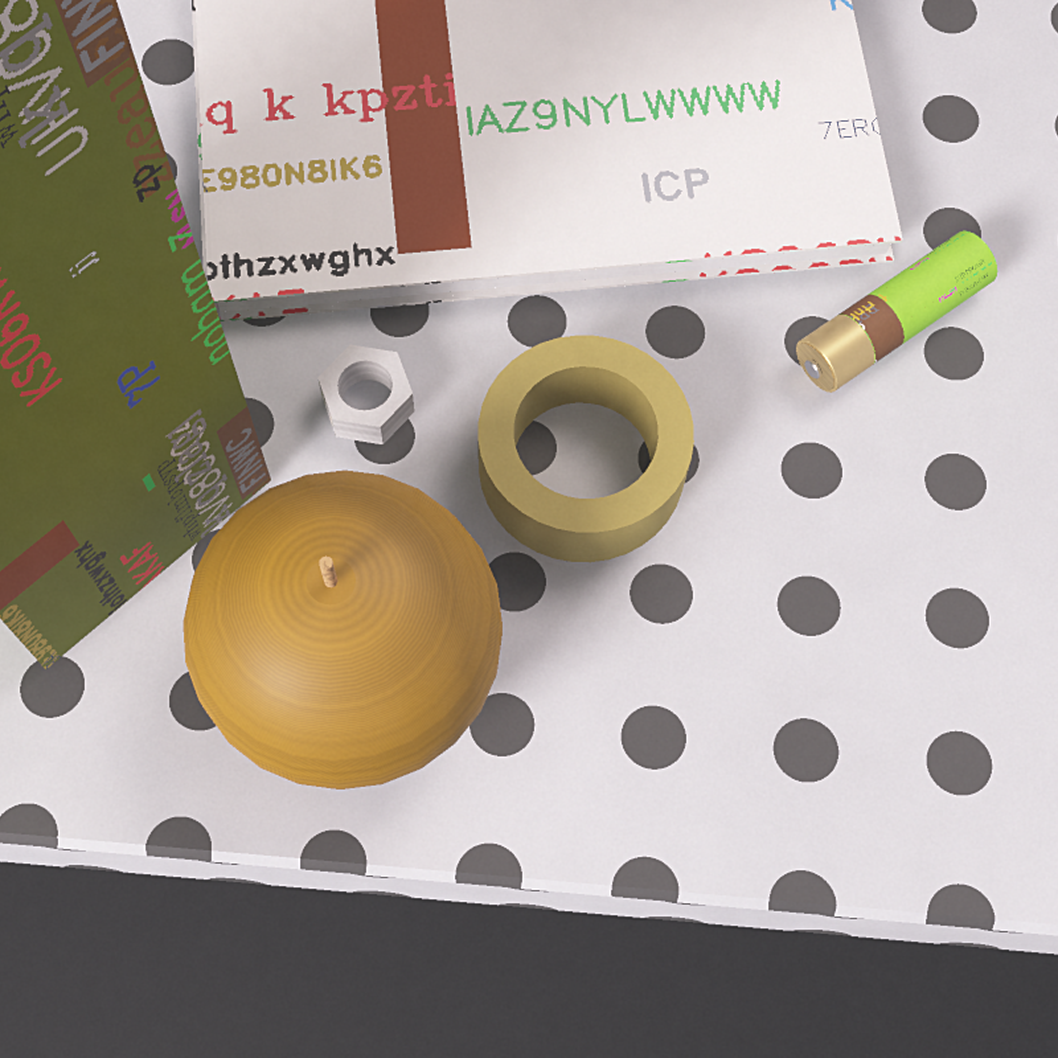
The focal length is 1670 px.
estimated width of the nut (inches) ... 0.7
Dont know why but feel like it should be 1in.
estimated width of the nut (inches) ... 0.7
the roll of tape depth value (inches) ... 15
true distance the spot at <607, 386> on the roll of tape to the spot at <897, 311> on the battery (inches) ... 2.7
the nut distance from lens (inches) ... 15.3
